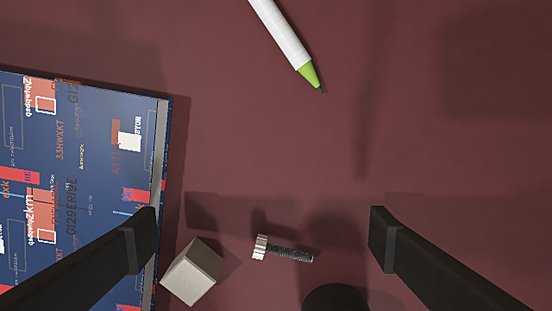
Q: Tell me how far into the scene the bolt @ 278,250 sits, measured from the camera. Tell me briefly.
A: Roughly 167 millimeters from the viewpoint.
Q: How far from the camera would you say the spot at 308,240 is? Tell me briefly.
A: Somewhere near 176 millimeters.
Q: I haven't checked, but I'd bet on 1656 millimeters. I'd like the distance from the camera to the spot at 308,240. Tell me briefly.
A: Close to 176 millimeters.
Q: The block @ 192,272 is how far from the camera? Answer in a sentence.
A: It's about 157 millimeters away.
